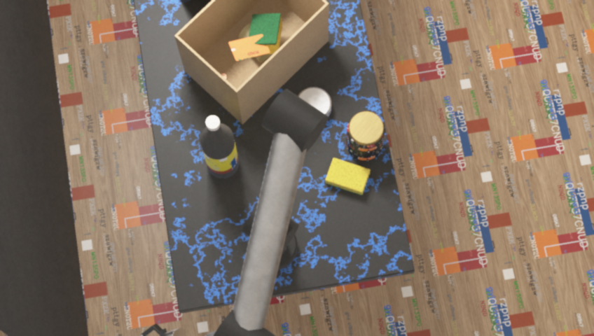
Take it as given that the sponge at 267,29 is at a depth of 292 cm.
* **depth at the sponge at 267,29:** 292 cm.
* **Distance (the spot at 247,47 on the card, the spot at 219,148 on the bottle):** 28 cm.
